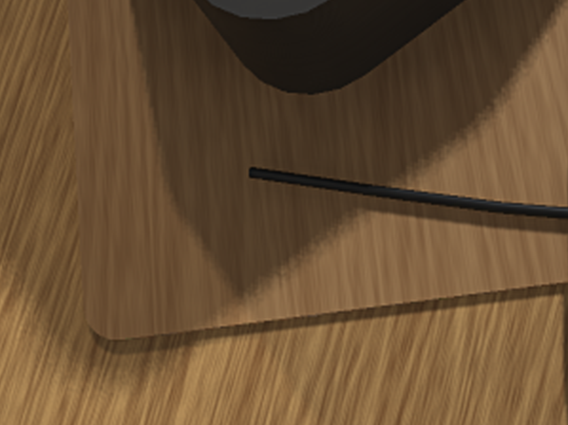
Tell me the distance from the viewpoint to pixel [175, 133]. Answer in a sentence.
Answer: In camera coordinates, pixel [175, 133] has a depth of 0.401 m.
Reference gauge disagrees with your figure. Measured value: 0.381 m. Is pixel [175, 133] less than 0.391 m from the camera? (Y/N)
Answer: Y
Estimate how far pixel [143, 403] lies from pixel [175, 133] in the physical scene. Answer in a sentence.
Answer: From pixel [175, 133] to pixel [143, 403] it is 0.098 m.
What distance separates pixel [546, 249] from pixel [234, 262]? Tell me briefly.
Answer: Straight-line distance, pixel [546, 249] to pixel [234, 262]: 0.105 m.
